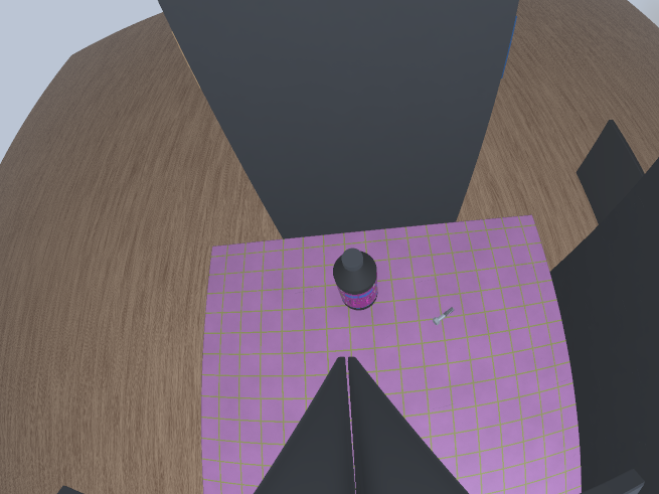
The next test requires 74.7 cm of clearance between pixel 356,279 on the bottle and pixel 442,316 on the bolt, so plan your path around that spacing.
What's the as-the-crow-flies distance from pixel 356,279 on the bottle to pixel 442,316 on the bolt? 18.7 cm
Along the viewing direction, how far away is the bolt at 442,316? 55.5 cm
